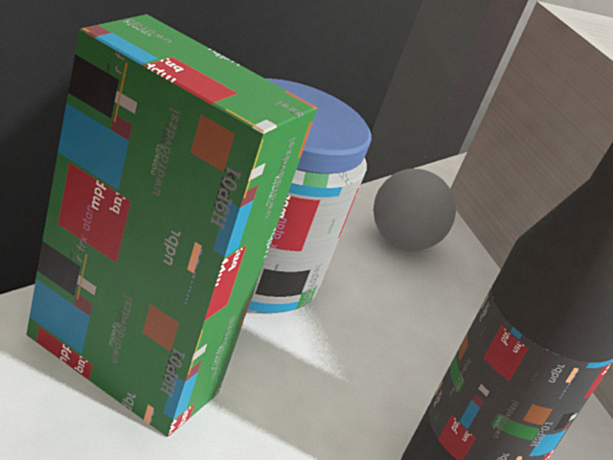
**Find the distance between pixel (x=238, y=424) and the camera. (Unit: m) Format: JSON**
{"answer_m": 0.426}

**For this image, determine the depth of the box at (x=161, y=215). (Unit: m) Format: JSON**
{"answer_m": 0.358}

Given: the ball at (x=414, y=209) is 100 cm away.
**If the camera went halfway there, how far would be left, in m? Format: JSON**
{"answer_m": 0.5}

